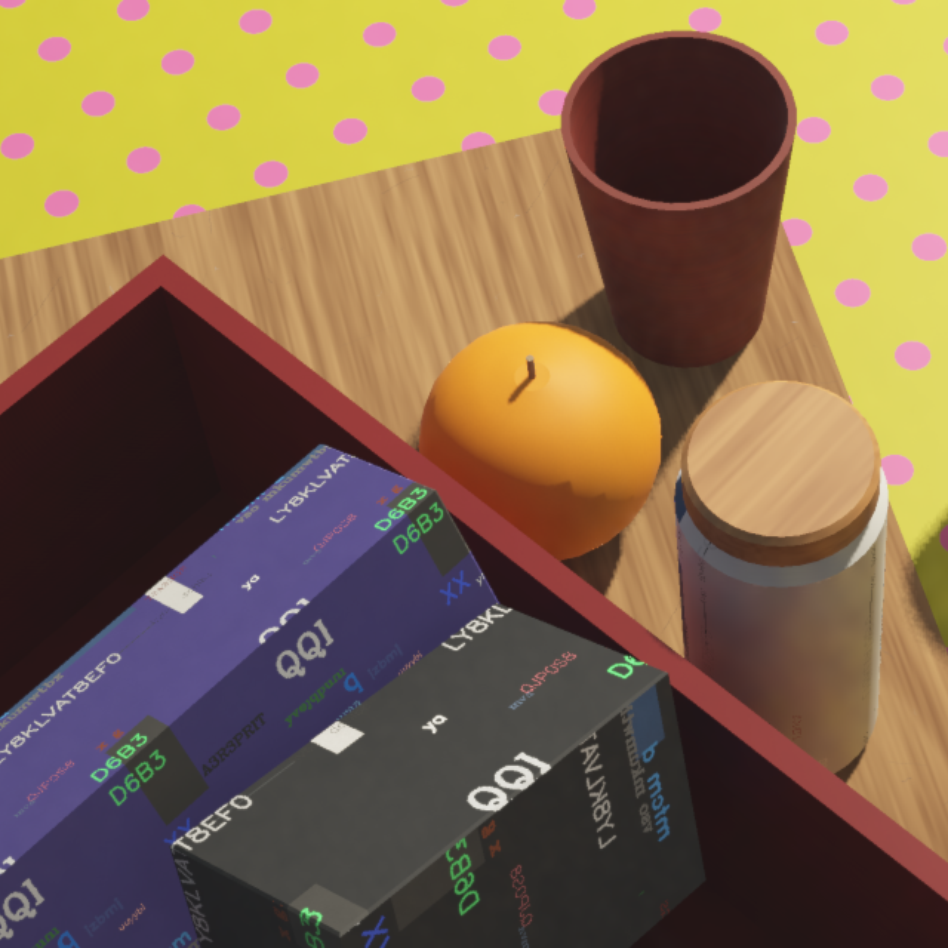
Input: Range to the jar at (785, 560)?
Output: The camera is 83.3 cm from the jar at (785, 560).
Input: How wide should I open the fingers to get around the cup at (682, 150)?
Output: roughly 7.2 cm
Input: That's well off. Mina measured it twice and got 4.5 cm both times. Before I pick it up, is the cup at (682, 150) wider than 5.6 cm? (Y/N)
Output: N
